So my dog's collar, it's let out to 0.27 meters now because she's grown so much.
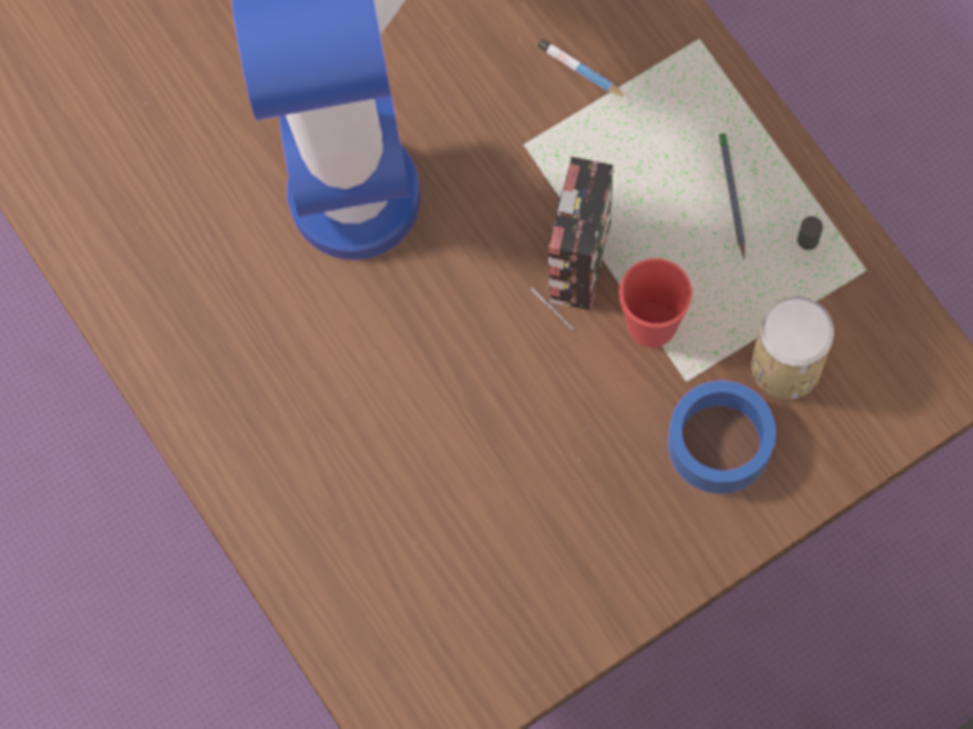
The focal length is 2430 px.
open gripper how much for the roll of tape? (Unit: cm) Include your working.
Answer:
Distance from the camera ≈ 226.5 cm
Opposite edges: (668, 438), (774, 438)
Apparent size = 774 - 668 = 106 px
Real size = distance from the camera * apparent size / focal length = 226.5 * 106 / 2430 = 9.9 cm
